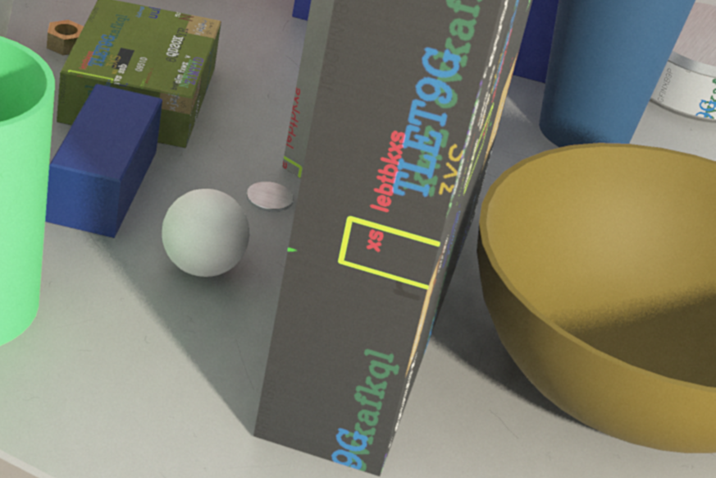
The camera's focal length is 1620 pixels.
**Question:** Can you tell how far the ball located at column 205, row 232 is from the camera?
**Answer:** ~71.7 cm

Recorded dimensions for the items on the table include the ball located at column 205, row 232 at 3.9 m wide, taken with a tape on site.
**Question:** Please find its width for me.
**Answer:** That 3.9 m doesn't fit this picture. I'd estimate 3.9 cm.

